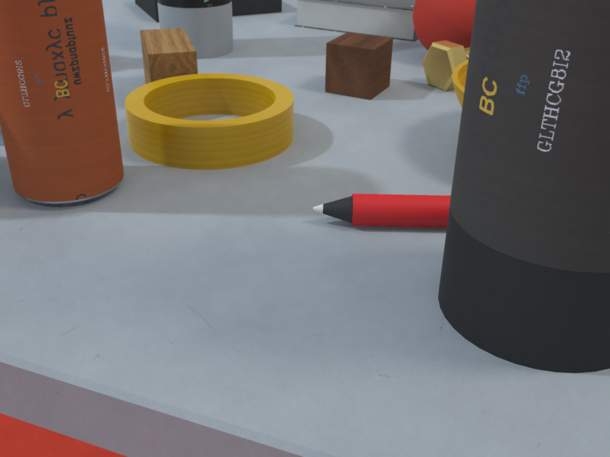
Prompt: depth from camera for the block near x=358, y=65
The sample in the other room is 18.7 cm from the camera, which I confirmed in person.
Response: 46.6 cm.

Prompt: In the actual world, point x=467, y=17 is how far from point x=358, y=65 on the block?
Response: 10.9 cm.

